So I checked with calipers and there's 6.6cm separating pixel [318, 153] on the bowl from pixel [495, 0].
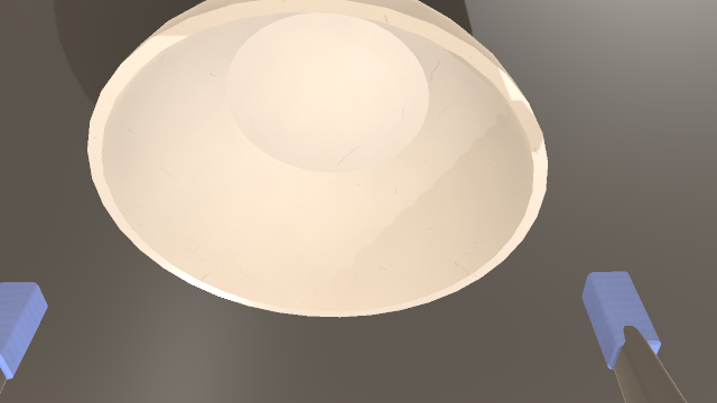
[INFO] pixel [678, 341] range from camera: 27.2cm
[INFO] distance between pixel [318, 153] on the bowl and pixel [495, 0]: 6.6cm
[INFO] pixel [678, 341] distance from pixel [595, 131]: 13.5cm
